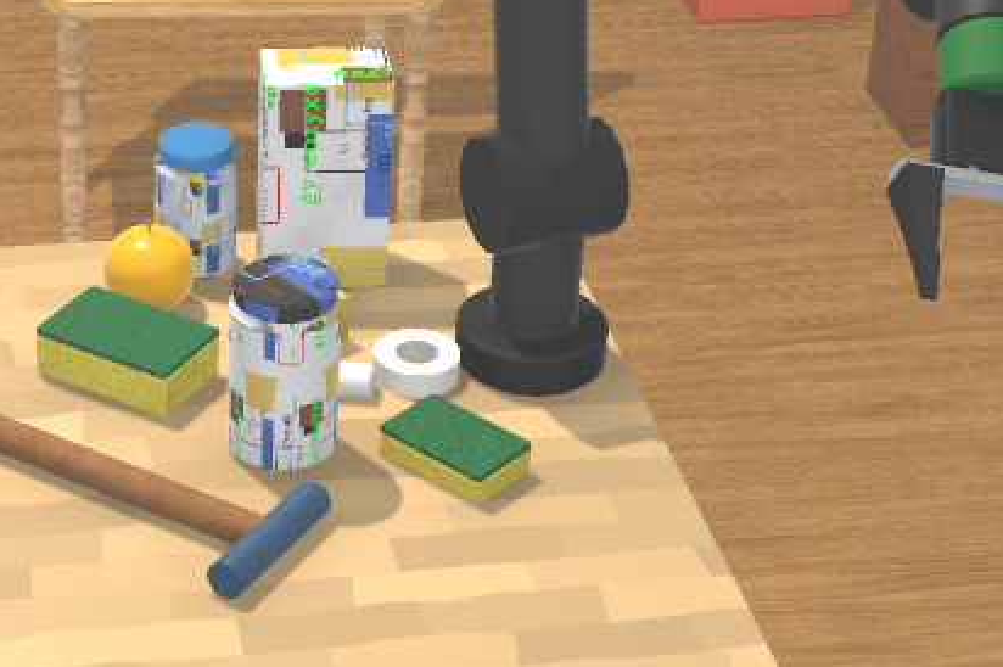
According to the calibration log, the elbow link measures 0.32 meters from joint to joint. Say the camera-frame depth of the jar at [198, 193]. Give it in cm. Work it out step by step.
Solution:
Real size ≈ 5.9 cm
Edge pixels: (157, 200), (234, 200)
Apparent size = 234 - 157 = 77 px
Focal length ≈ 2670 px
Depth = focal length * real size / apparent size = 2670 * 5.9 / 77 = 204.6 cm
